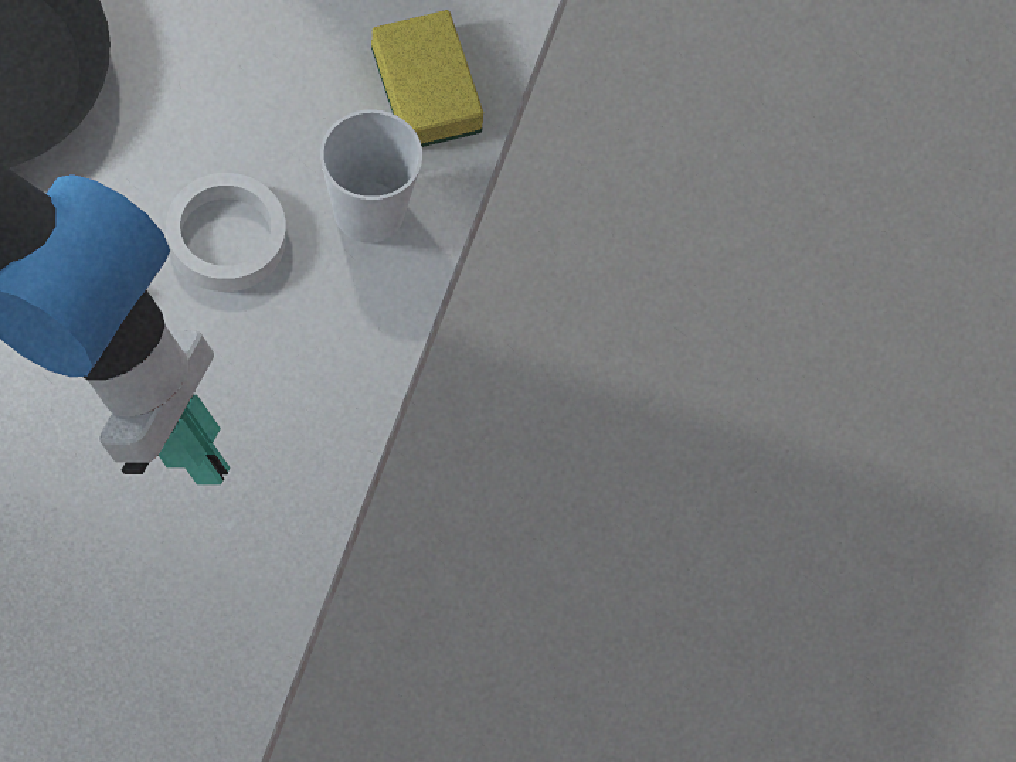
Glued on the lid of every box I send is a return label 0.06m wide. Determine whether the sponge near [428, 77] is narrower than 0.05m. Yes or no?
no
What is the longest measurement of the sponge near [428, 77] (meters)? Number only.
0.11
